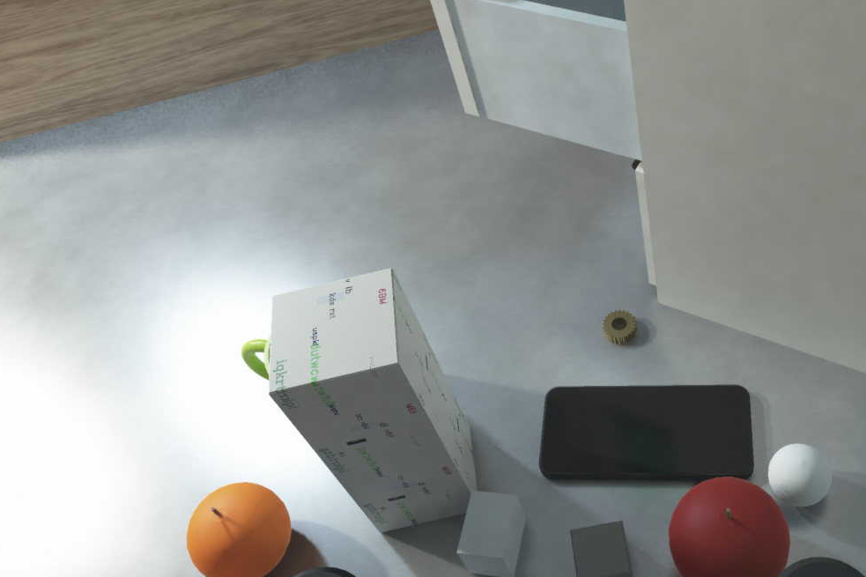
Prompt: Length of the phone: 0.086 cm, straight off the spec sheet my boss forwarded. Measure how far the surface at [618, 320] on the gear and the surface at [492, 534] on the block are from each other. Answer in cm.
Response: Straight line: 19.9 cm.

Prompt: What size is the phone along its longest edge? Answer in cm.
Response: It looks closer to 14.7 cm, so I'd double-check that 0.086 cm.

